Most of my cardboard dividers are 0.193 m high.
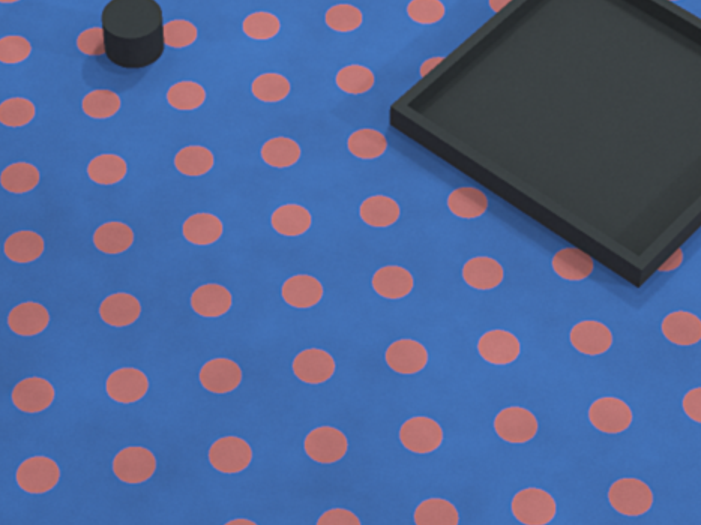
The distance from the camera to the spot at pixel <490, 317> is 1.157 m.
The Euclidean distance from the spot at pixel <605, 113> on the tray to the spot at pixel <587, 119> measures 0.01 m.
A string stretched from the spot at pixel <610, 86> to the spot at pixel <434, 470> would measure 0.253 m.
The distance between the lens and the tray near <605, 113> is 1.233 m.
